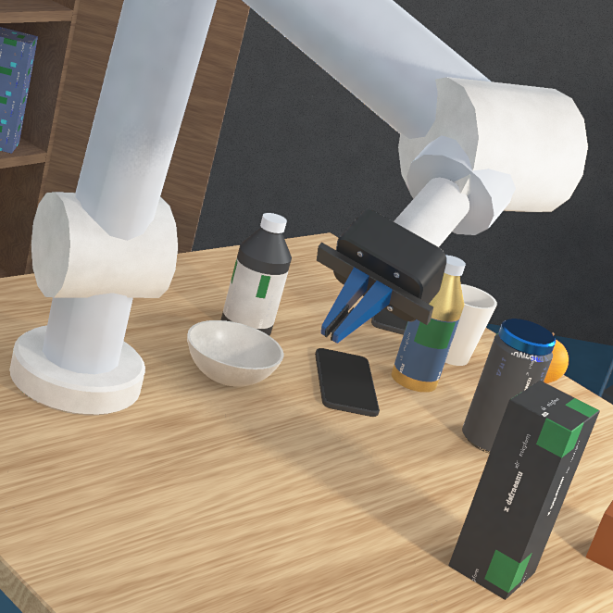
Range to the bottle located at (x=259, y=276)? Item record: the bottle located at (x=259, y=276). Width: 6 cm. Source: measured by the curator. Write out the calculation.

Actual size ~ 6.0 cm (from the question)
Opposite edges: (235, 264), (285, 278)
Apparent size = sqrt((285 - 235)**2 + (278 - 264)**2) = 52 px
Focal length ~ 1330 px
Distance from the camera = focal length * actual size / apparent size = 1330 * 6.0 / 52 = 153.5 cm
